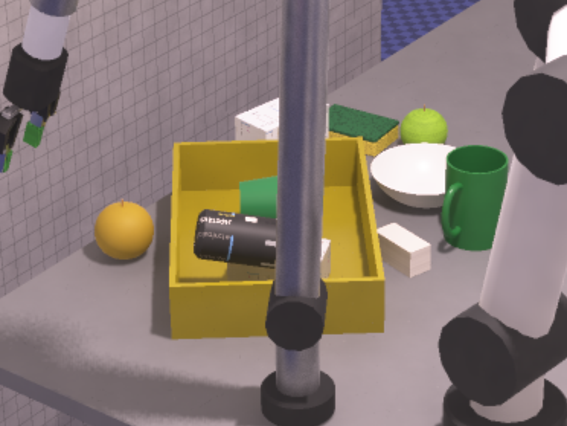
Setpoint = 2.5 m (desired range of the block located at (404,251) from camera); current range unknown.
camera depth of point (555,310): 2.06 m
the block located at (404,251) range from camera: 2.43 m
